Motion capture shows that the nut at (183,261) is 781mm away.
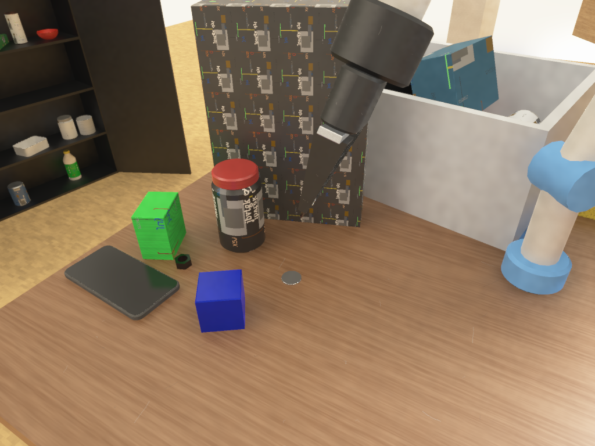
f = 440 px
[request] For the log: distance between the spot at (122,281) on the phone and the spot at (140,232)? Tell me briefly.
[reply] 87mm
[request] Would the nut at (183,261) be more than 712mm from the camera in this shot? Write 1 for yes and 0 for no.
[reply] 1
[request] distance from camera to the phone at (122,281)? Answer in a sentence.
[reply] That's 725mm.
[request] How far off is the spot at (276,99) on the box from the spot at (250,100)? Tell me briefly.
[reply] 47mm
